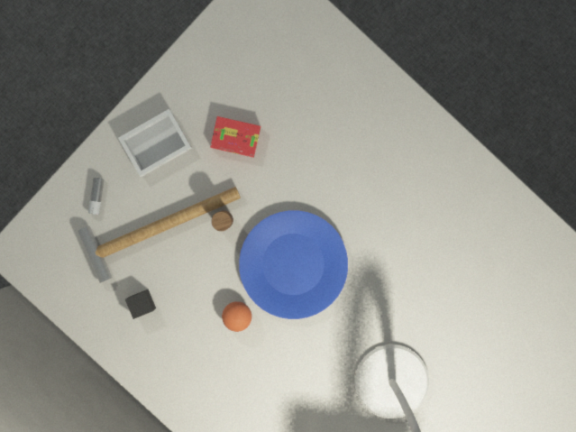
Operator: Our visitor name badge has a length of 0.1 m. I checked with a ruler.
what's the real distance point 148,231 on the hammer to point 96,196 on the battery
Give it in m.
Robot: 0.12 m
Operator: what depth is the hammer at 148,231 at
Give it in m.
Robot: 1.47 m
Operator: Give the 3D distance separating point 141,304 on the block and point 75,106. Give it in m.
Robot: 0.95 m
